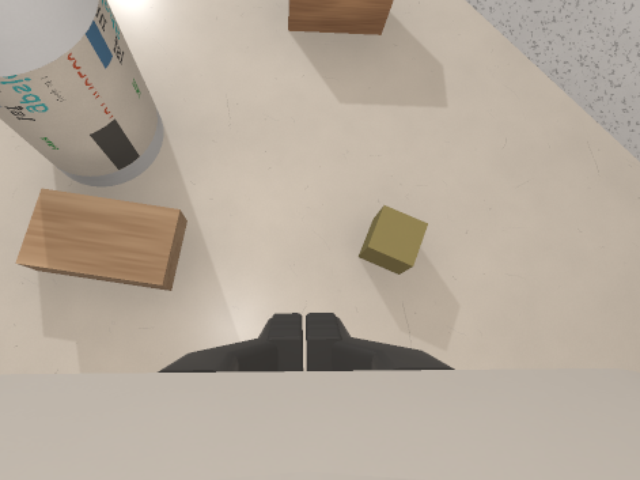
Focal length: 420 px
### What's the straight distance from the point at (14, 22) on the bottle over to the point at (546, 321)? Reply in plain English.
That's roughly 0.263 m.

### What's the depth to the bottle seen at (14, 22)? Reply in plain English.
Approximately 0.116 m.

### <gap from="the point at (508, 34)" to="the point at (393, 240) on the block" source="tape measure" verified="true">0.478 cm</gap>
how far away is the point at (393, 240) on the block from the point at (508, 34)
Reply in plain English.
Roughly 0.478 m. The 0.478 cm figure must have the wrong number or unit.

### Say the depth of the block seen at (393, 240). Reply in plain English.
0.211 m from the camera.

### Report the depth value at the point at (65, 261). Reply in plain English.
Maybe 0.194 m.

